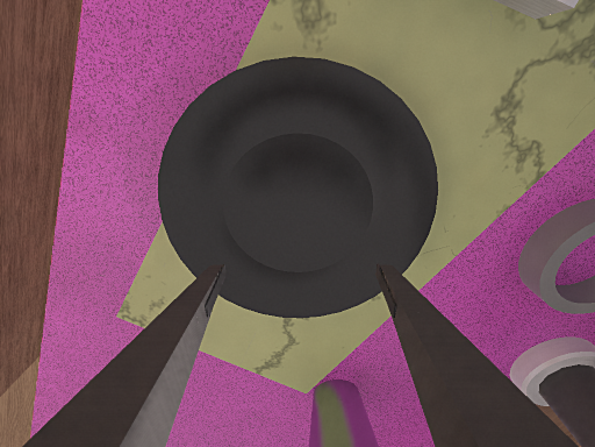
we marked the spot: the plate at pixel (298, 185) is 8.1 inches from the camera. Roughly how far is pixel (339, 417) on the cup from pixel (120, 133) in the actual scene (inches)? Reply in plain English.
The direct distance between pixel (339, 417) on the cup and pixel (120, 133) works out to 12.6 inches.
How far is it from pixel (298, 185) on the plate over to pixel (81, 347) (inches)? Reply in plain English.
The vector from pixel (298, 185) on the plate to pixel (81, 347) has a length of 11.6 inches.
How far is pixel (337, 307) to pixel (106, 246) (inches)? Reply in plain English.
From pixel (337, 307) to pixel (106, 246) it is 8.3 inches.
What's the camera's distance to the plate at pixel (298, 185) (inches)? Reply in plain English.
The plate at pixel (298, 185) sits 8.1 inches from the camera.
